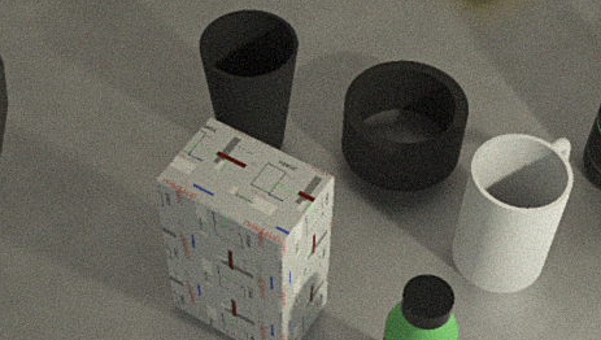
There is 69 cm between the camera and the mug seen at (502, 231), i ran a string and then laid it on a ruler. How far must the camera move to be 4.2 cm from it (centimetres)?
Going by the figure you gave, it's 64.8 cm.

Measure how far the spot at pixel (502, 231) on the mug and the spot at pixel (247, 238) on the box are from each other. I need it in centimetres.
Straight-line distance, the spot at pixel (502, 231) on the mug to the spot at pixel (247, 238) on the box: 18.6 cm.

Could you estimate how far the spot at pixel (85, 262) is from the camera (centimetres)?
The spot at pixel (85, 262) has a depth from the camera of 75.6 cm.

